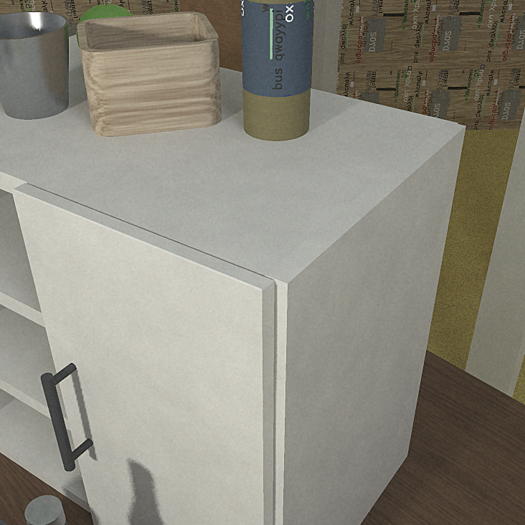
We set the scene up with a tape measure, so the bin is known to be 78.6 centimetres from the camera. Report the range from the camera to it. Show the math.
Depth ≈ 78.6 cm (as stated)
So the depth is 78.6 cm.
